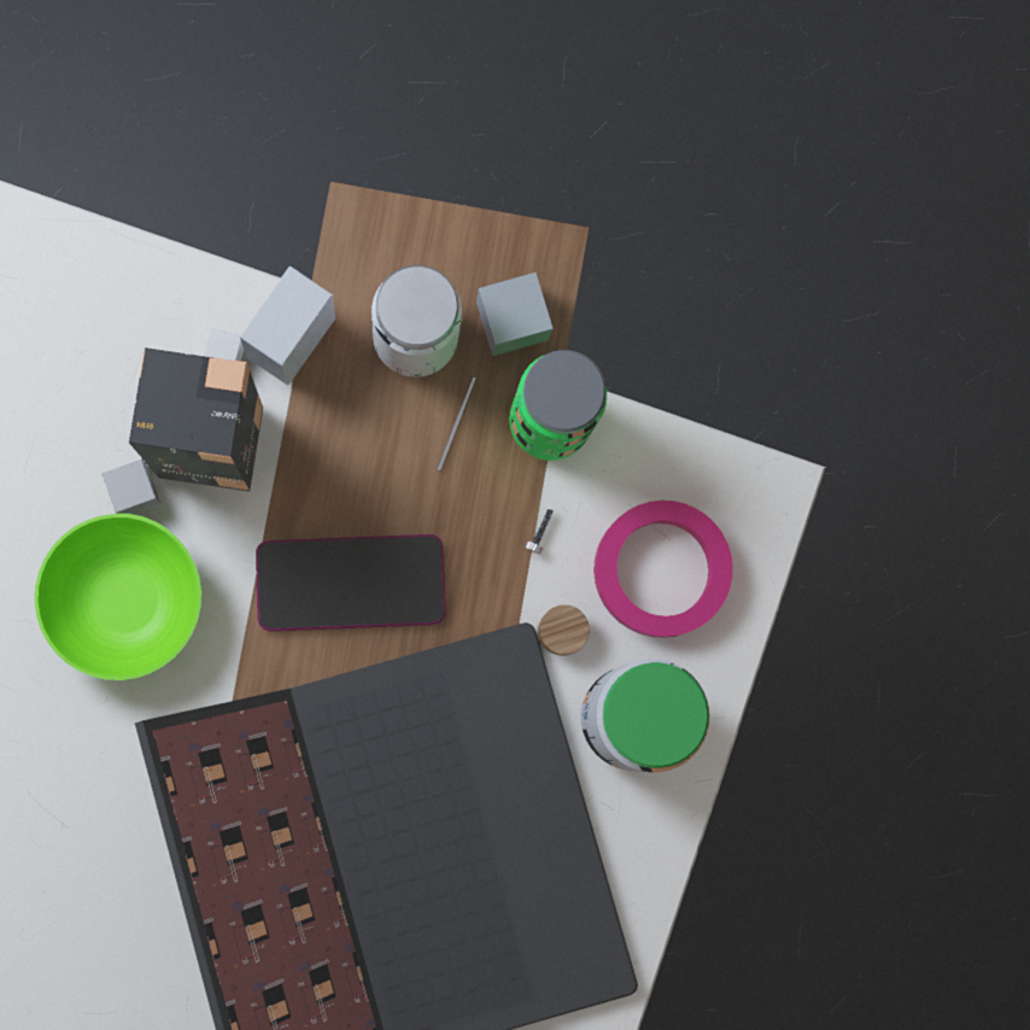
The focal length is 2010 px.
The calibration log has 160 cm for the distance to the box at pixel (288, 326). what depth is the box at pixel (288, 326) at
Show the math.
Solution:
Depth = 160.0 cm (as stated)
So the depth is 160.0 cm.
